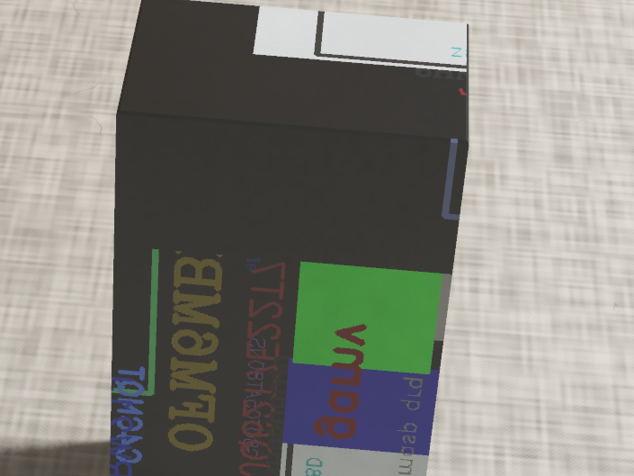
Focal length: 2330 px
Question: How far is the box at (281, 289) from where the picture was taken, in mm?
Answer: 628 mm

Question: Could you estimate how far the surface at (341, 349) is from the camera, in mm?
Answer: 639 mm

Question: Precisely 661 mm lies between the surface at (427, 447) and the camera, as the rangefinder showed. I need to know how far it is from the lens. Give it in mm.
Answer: 661 mm

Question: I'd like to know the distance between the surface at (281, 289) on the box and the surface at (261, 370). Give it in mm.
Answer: 29 mm

